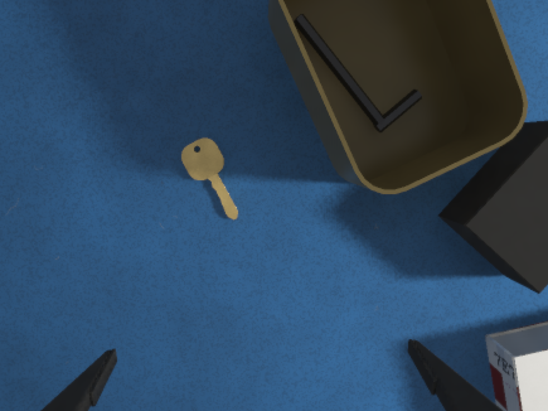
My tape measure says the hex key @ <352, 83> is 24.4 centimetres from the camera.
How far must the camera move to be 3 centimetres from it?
21.4 centimetres

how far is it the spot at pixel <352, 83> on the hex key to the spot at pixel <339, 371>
18.4 centimetres

